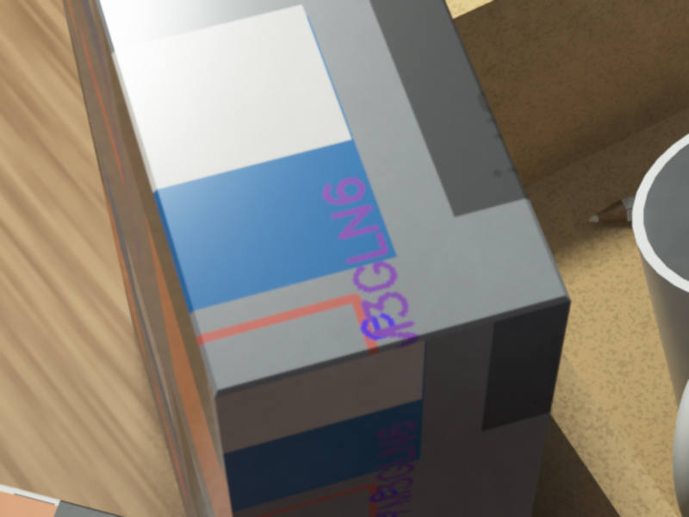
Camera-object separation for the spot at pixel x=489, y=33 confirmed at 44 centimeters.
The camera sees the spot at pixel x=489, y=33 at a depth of 44 centimeters.
